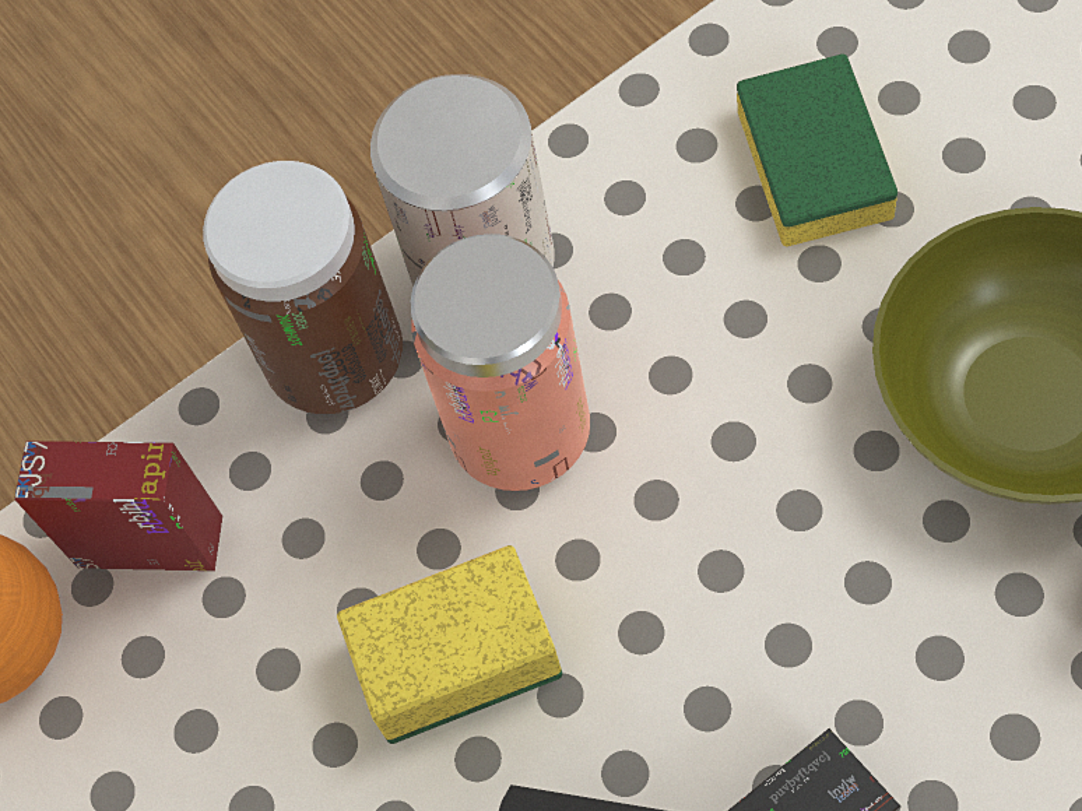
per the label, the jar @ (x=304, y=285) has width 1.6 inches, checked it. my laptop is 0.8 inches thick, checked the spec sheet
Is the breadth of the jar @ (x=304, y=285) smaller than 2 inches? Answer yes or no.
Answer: yes
